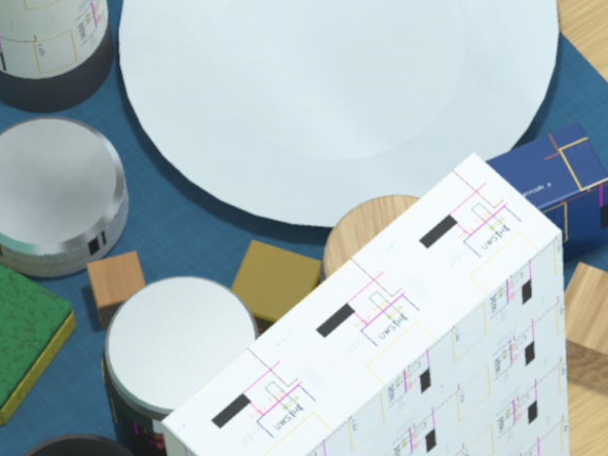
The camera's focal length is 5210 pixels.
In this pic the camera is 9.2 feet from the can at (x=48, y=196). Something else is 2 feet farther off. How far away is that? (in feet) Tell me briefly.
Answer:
Going by the figure you gave, it's 11.2 feet.
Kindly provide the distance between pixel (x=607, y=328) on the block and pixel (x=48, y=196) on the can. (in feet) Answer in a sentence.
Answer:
The straight-line distance between pixel (x=607, y=328) on the block and pixel (x=48, y=196) on the can is 1 foot.
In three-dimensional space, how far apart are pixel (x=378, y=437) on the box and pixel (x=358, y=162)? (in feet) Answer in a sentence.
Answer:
Between pixel (x=378, y=437) on the box and pixel (x=358, y=162), the distance is 1.2 feet.
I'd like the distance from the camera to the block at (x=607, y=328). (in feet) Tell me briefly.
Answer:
The block at (x=607, y=328) sits 9 feet from the camera.
